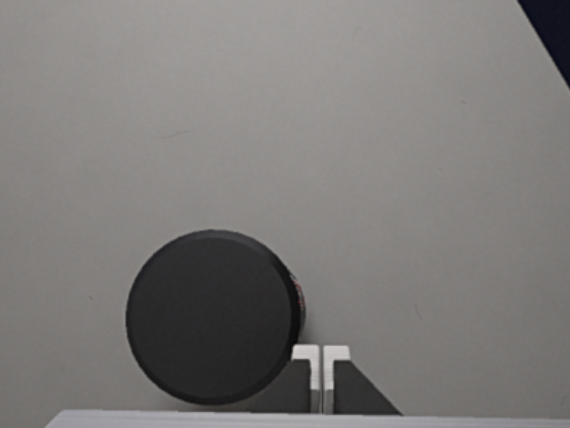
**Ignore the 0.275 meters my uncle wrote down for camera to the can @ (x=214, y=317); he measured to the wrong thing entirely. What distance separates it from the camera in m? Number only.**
0.236

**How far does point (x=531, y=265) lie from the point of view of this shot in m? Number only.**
0.339

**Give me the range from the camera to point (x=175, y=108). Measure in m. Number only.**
0.367

